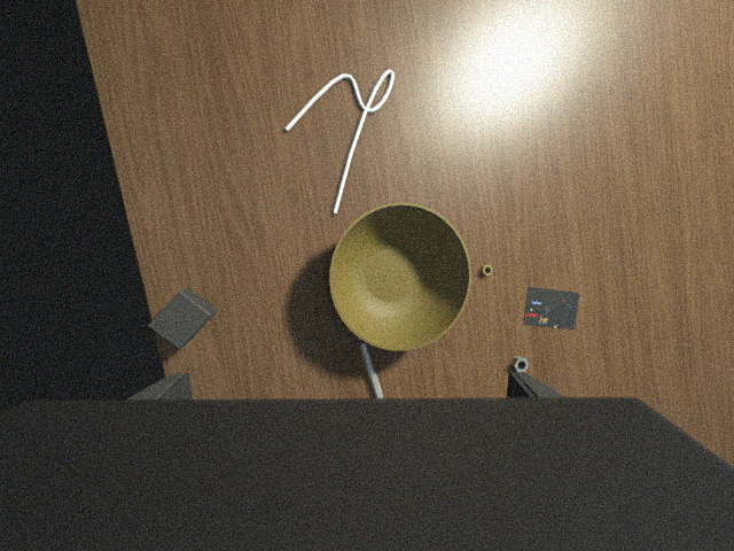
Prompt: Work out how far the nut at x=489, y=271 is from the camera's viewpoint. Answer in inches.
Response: About 18.3 in.

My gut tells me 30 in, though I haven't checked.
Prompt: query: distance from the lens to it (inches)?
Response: About 18.3 in.

